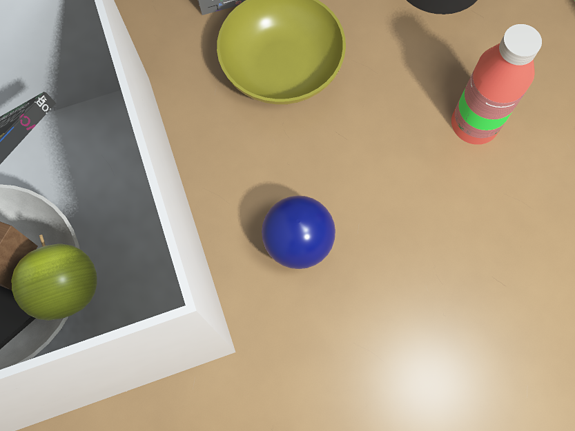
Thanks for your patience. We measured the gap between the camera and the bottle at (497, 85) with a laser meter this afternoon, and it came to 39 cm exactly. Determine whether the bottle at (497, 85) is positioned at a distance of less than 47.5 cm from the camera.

Yes

